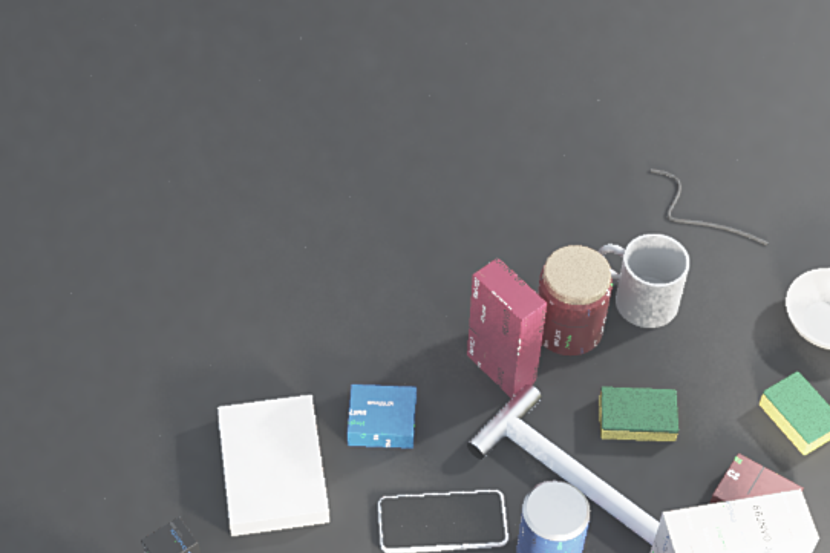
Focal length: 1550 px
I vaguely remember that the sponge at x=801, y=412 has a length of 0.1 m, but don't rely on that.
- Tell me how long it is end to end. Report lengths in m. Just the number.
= 0.09
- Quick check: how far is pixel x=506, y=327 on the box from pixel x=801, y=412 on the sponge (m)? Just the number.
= 0.38
